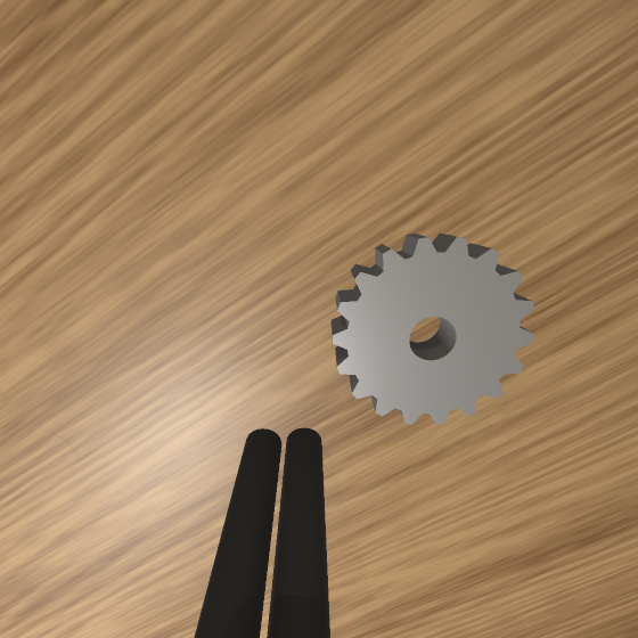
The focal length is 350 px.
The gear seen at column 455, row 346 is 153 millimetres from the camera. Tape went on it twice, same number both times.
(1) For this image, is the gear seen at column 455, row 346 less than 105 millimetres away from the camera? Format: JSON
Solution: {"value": false}
